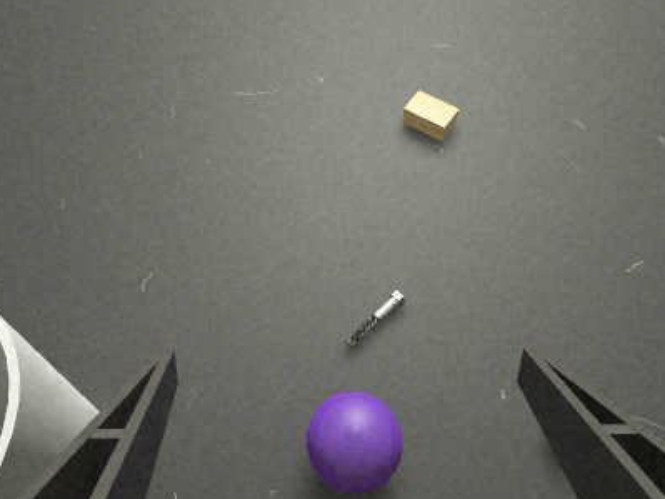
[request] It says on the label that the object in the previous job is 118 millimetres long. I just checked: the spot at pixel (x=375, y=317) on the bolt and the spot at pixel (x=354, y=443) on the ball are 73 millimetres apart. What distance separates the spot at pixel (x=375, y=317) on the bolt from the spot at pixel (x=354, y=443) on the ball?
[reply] 73 millimetres
